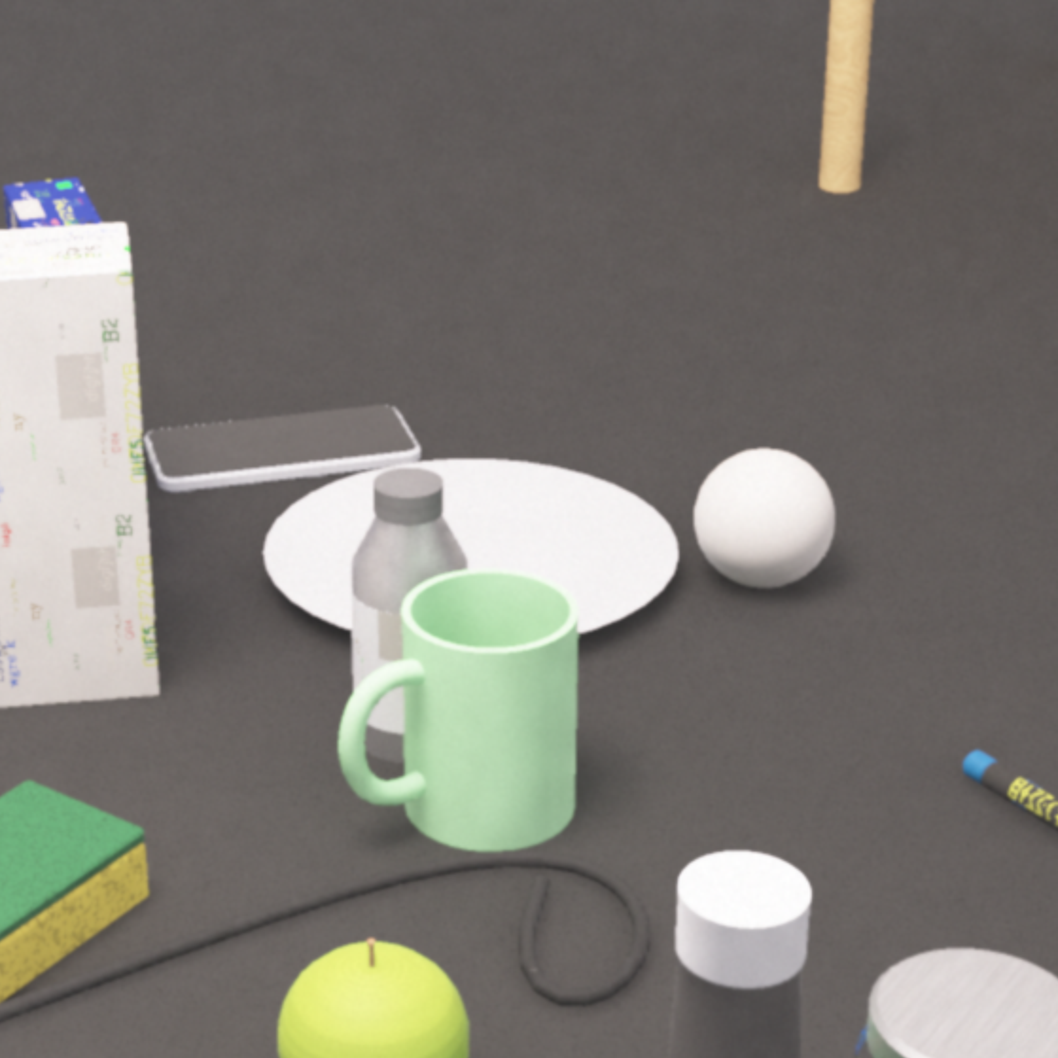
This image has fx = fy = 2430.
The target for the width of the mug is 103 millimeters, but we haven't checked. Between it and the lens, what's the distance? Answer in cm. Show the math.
Actual span ≈ 9.3 cm
Opposite edges: (347, 707), (574, 712)
Span in pixels = √((574 - 347)² + (712 - 707)²) = 227 px
Distance from the camera = focal length · actual span / span in pixels = 2430 · 9.3 / 227 = 99.6 cm
